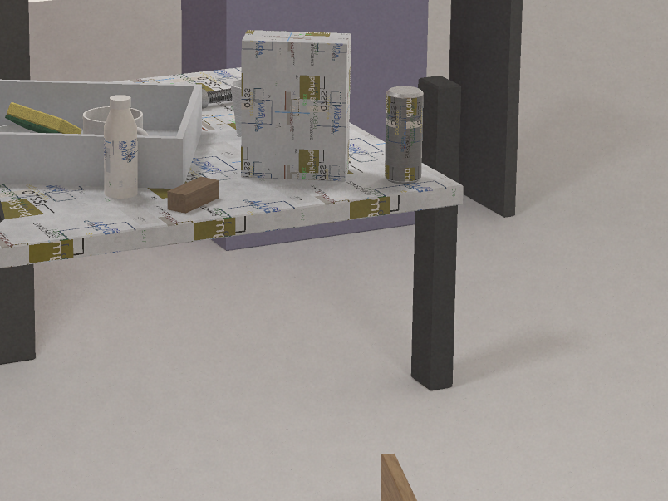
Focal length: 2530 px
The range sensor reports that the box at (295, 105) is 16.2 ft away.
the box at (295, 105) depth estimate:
16.2 ft
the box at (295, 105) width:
0.7 ft
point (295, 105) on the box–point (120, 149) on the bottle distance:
1.2 ft
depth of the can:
16.1 ft
